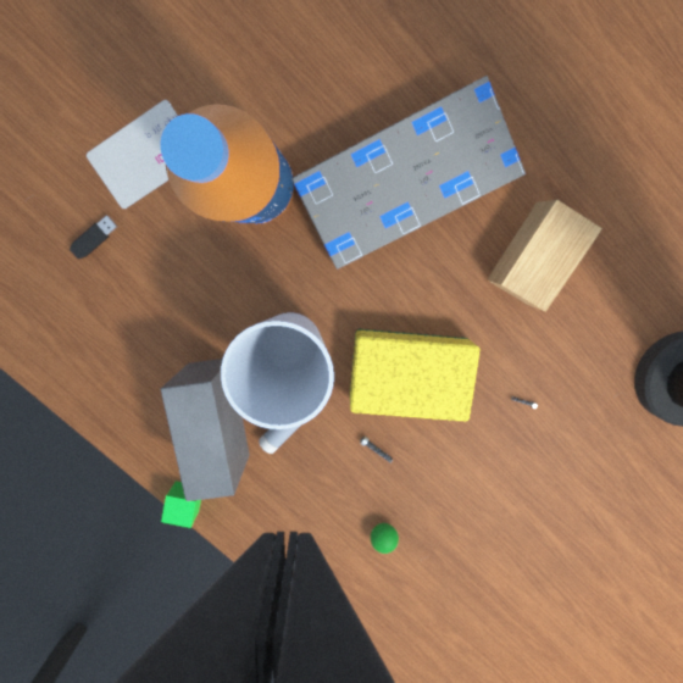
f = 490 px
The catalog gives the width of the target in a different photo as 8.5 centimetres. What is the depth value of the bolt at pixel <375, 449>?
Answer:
about 47.9 centimetres
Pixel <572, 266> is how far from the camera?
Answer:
about 40.7 centimetres
